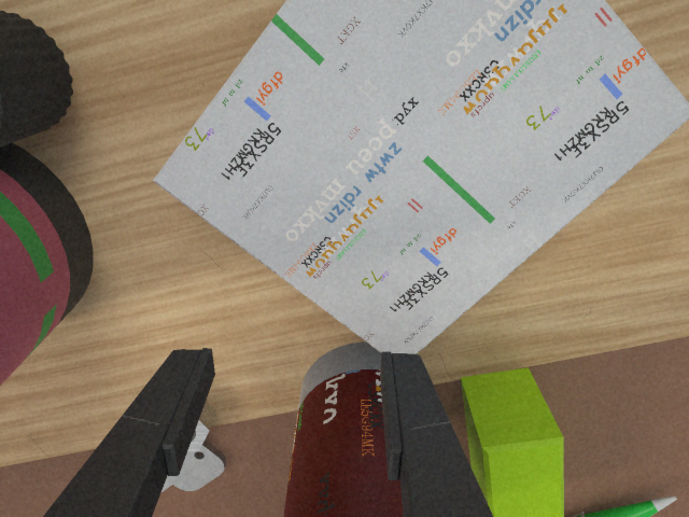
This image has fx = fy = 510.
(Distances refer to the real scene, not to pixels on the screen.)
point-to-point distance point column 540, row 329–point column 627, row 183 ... 5 centimetres
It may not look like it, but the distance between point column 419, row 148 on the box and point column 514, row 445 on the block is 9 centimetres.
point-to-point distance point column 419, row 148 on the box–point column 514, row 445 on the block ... 9 centimetres
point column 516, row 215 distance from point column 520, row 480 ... 8 centimetres
